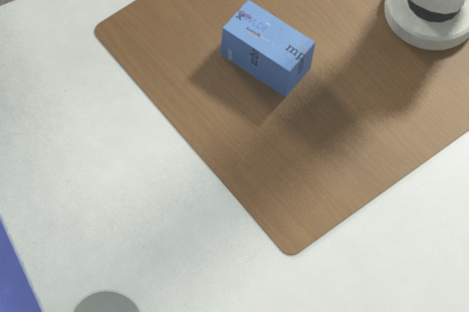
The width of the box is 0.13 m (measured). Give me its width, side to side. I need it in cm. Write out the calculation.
Physical size: about 13.0 cm (given)
No estimate is needed, so the answer is 13.0 cm.
